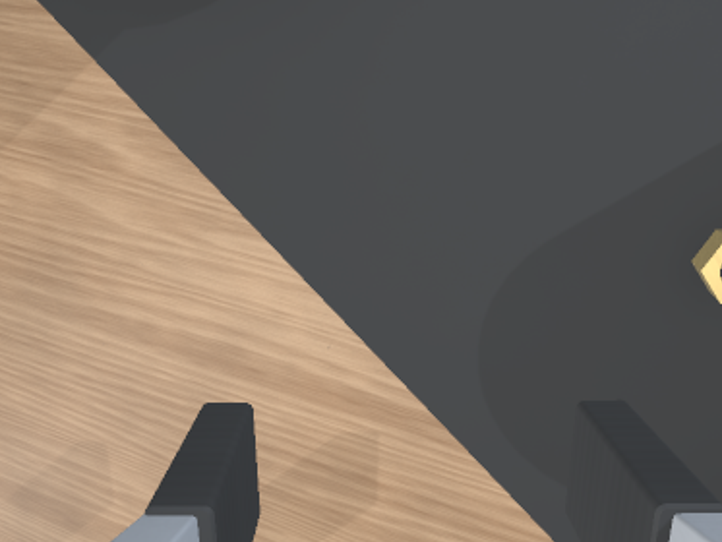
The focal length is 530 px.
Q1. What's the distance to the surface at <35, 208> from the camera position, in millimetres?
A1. 190 millimeters

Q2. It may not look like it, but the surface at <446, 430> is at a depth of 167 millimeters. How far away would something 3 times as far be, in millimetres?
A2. 501 millimeters

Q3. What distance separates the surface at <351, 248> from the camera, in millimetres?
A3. 158 millimeters

